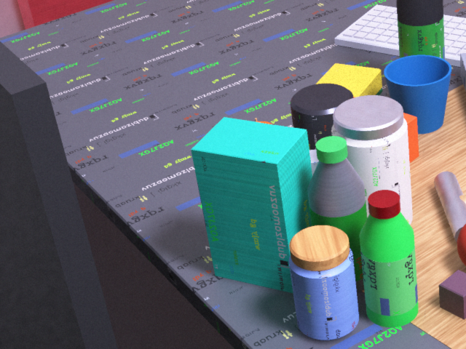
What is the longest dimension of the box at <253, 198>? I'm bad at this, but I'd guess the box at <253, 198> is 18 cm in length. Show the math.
Depth ≈ 106.7 cm
Endpoints: (249, 283), (252, 121)
Apparent size = √((252 - 249)² + (283 - 121)²) = 162 px
Focal length ≈ 1030 px
Actual size = depth · apparent size / focal length = 106.7 · 162 / 1030 = 16.8 cm
